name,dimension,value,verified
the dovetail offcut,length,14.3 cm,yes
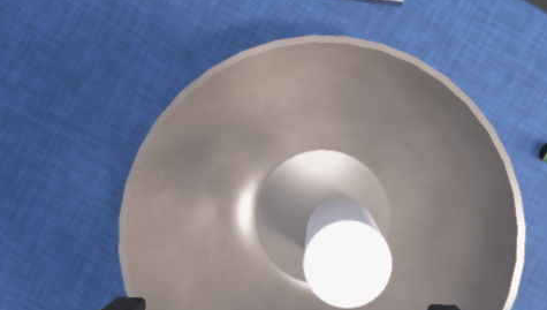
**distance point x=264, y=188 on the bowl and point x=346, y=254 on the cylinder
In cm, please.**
I'd say 7.9 cm.

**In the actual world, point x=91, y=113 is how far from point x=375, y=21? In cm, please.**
They're about 16.3 cm apart.

